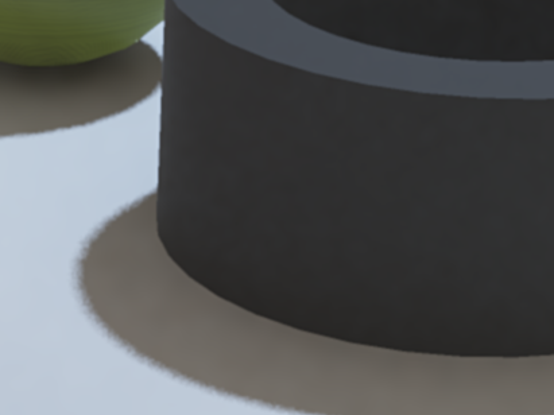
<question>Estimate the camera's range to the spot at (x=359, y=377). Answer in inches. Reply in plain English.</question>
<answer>Maybe 21.4 inches.</answer>
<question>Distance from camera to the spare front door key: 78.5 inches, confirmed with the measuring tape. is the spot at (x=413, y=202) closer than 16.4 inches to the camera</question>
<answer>No</answer>
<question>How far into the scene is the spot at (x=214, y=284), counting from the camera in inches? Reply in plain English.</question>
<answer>Close to 22.5 inches.</answer>
